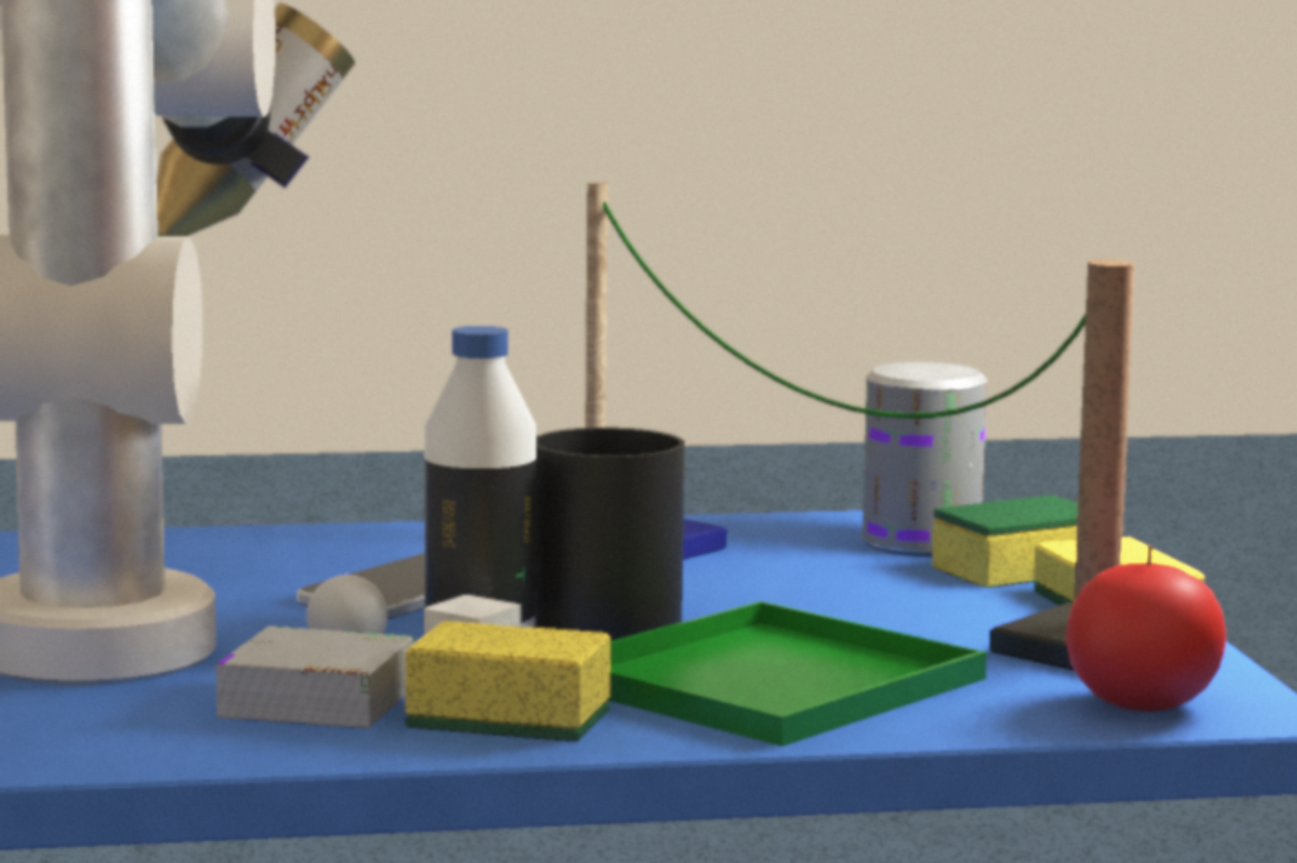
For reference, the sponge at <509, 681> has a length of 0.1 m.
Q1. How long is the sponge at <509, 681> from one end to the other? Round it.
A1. 0.1 m.

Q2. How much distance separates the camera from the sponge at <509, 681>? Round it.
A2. 1.5 m.

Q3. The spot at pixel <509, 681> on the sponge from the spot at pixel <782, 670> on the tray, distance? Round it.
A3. 0.2 m.

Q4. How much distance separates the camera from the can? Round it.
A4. 1.8 m.

